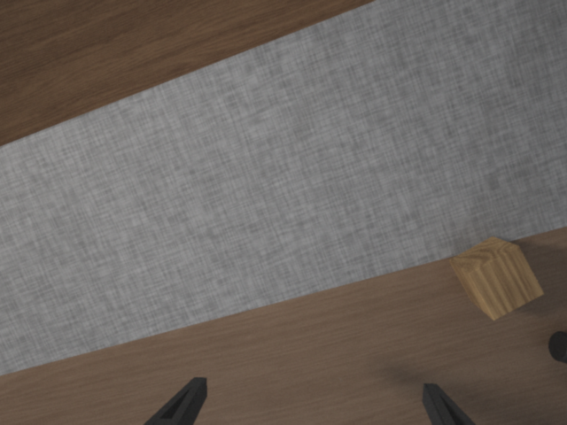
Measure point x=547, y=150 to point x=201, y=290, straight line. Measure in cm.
Around 21.2 cm, point to point.
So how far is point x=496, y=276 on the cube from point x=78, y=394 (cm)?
Estimated: 25.2 cm.
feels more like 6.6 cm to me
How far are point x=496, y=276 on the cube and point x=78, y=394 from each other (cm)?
About 25.2 cm apart.
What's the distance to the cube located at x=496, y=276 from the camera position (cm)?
Maybe 16.2 cm.
